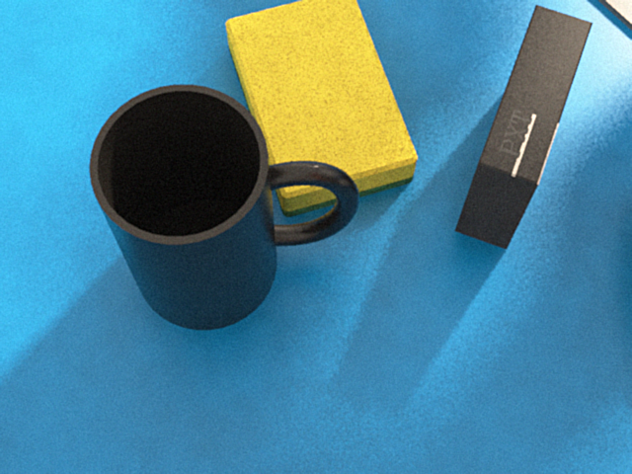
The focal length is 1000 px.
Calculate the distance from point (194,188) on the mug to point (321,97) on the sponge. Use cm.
7.5
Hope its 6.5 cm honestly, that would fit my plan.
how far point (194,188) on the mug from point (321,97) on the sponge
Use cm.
7.5
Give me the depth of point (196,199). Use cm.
48
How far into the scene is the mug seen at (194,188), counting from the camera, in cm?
46.8
